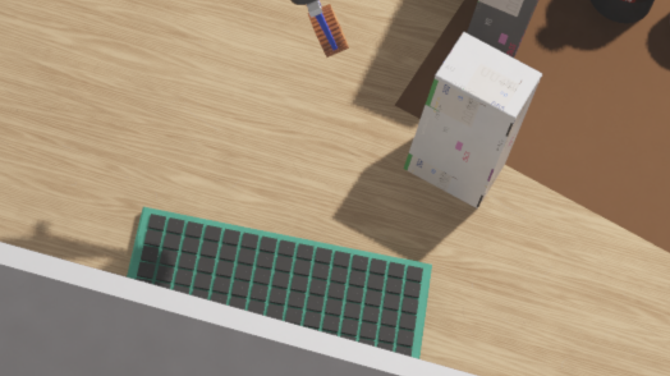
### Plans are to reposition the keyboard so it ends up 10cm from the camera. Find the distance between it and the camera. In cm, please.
210

